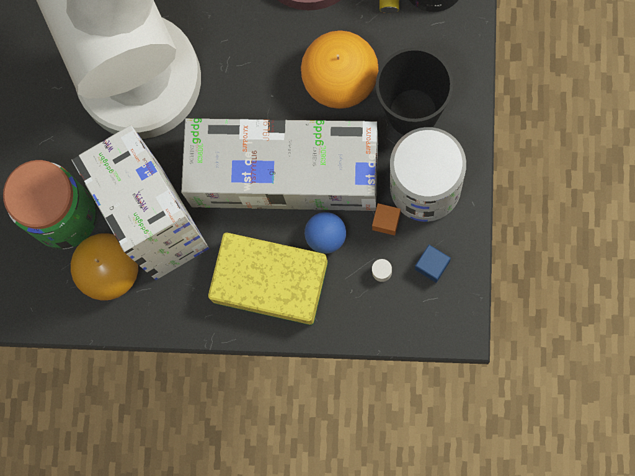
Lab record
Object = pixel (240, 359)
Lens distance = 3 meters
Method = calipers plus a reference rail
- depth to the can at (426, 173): 1.76 meters
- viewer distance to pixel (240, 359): 3 meters
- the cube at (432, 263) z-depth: 1.86 meters
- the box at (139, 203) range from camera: 1.69 meters
